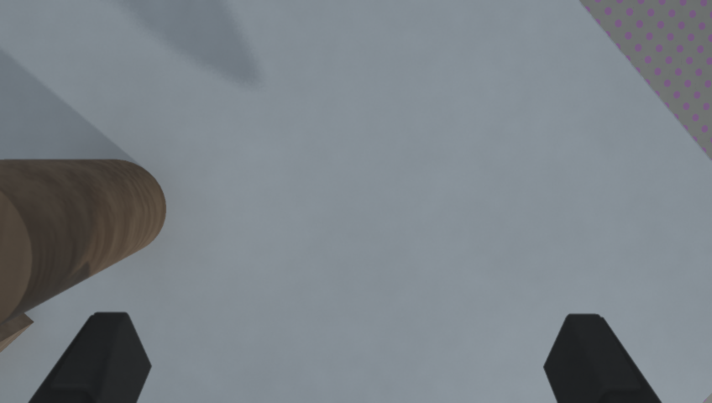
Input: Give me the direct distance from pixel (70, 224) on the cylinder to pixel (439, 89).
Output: Around 12.1 cm
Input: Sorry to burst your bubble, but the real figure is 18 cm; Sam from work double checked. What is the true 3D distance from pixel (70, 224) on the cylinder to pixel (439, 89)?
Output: 18 cm
